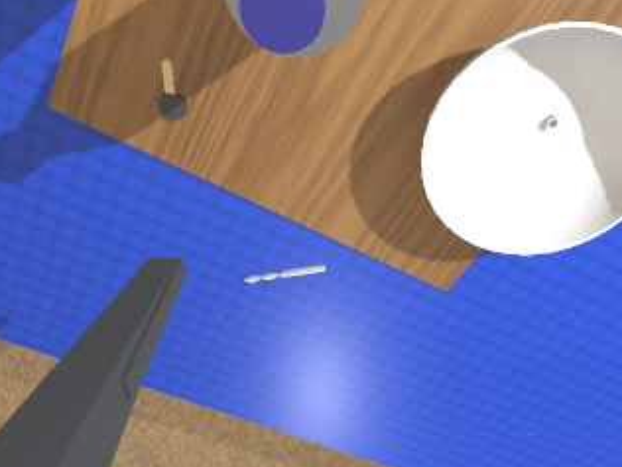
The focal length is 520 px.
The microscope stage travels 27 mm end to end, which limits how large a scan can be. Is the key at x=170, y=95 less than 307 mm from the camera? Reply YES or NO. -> NO
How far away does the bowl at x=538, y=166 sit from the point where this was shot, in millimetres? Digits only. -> 418
